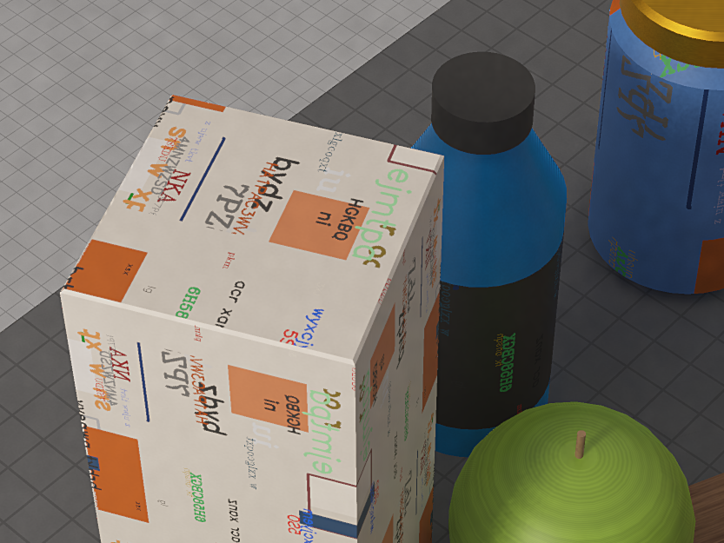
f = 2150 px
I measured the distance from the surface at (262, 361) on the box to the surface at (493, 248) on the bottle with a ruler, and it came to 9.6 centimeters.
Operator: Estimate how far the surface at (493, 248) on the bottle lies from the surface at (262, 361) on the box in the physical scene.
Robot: 9.6 centimeters
